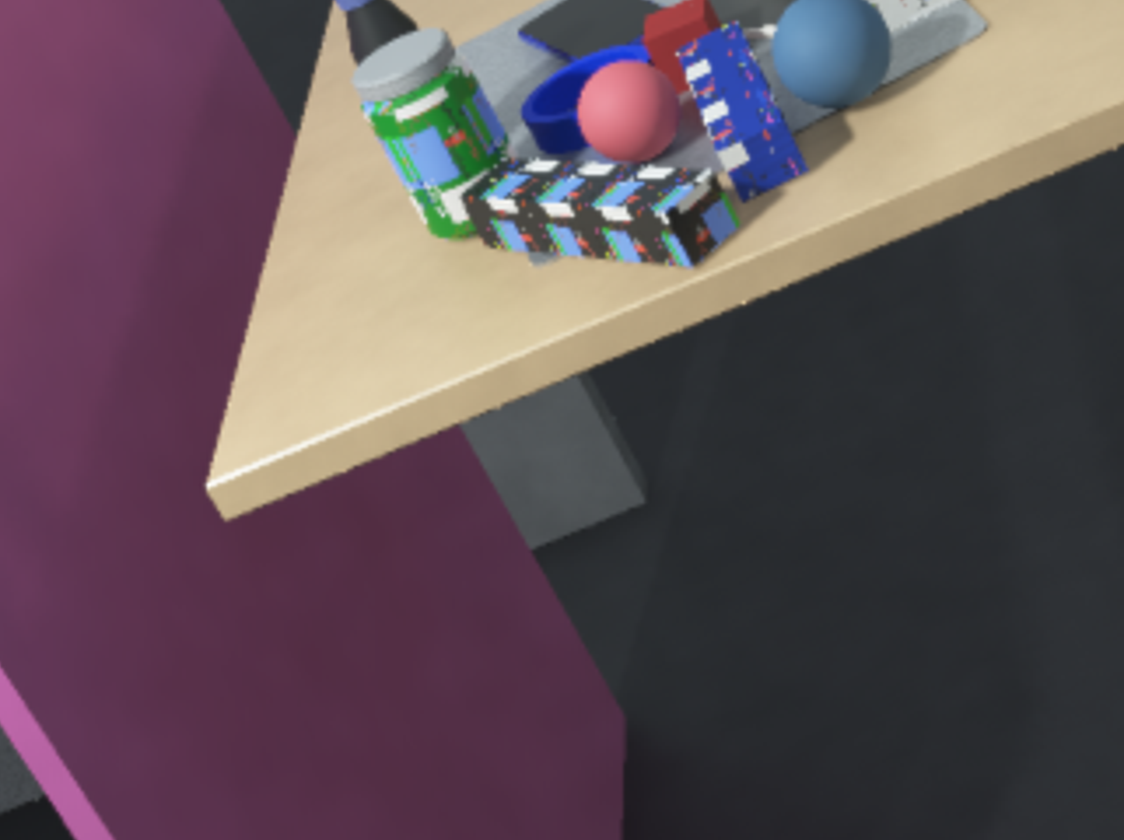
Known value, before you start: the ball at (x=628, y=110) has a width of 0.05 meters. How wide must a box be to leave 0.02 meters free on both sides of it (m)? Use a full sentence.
It works out to 0.09 meters.
